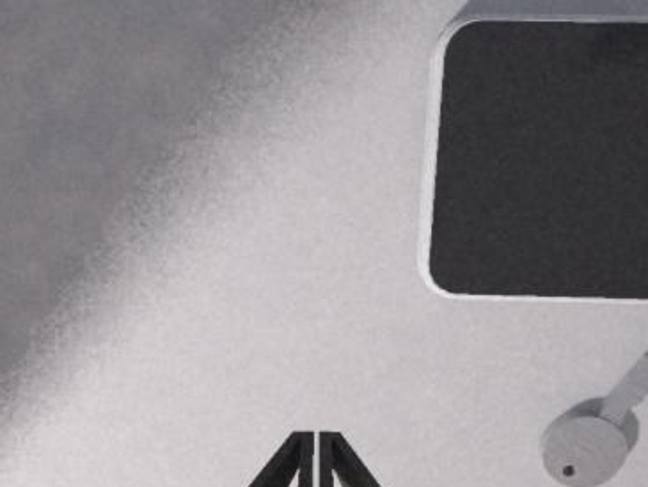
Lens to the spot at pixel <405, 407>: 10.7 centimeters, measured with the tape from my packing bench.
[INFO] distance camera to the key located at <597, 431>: 10.6 centimeters.
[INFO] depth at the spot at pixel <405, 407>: 10.7 centimeters.
